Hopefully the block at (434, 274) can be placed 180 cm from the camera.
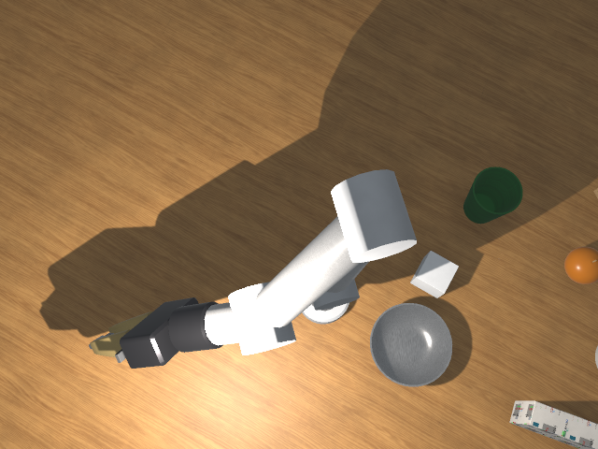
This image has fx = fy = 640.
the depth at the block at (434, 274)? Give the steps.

Physical span ≈ 5.8 cm
Opposite edges: (419, 266), (450, 283)
Apparent span = √((450 - 419)² + (283 - 266)²) = 35 px
Distance from the camera = focal length · physical span / apparent span = 640 · 5.8 / 35 = 106.1 cm
